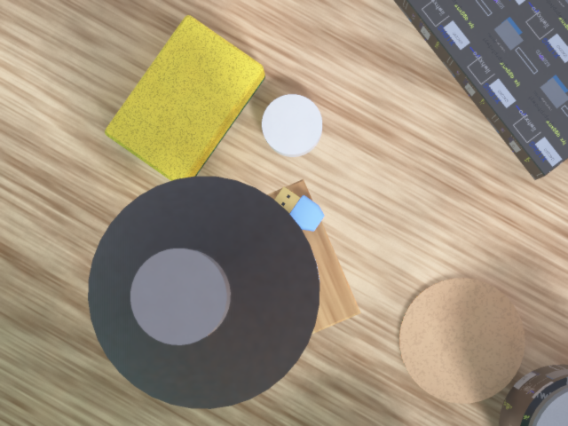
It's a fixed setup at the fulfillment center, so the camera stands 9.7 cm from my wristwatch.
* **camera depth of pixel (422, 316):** 83.5 cm
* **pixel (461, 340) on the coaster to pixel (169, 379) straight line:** 45.2 cm
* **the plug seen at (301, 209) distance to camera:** 66.3 cm
